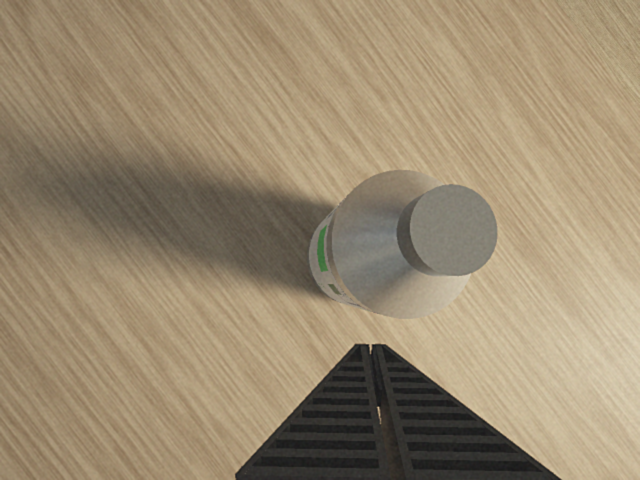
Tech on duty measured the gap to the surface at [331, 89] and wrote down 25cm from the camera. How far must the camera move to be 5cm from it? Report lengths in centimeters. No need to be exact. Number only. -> 20
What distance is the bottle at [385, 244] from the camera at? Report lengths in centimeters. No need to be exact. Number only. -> 13
